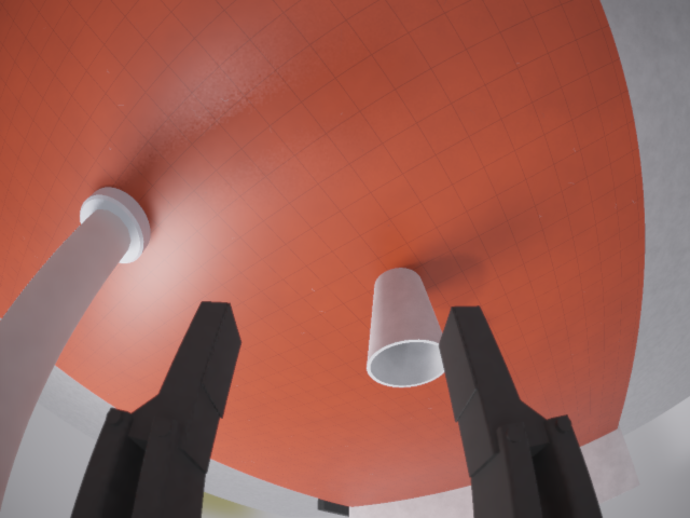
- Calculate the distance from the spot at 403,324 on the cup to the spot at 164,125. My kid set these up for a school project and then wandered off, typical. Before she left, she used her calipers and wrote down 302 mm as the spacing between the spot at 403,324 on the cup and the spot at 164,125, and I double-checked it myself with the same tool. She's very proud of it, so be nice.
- 302 mm.
